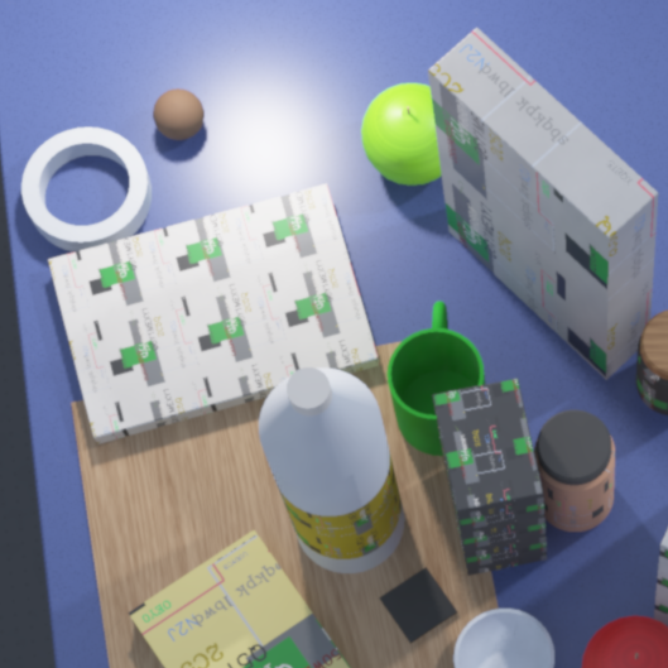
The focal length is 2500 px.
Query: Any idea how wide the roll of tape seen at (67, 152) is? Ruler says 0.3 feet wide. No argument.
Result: 0.3 feet.
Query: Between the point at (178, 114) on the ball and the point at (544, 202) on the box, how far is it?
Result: 1.2 feet.
